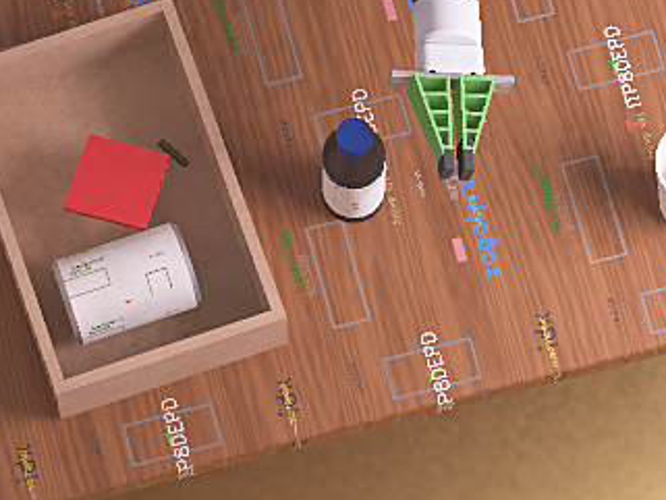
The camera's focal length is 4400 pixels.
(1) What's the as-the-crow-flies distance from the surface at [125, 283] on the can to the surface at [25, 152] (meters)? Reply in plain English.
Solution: Close to 0.18 meters.
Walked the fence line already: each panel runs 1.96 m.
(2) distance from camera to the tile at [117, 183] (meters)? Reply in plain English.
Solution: Maybe 3.68 meters.
